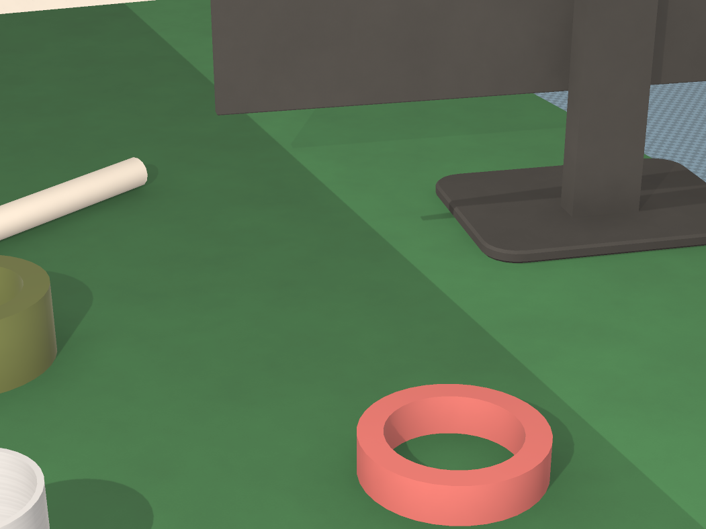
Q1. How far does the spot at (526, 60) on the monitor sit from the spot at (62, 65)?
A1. 25.7 inches

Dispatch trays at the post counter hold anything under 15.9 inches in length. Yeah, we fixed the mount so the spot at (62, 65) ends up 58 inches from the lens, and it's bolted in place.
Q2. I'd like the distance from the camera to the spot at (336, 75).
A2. 38.4 inches

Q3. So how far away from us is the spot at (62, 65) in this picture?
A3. 58 inches

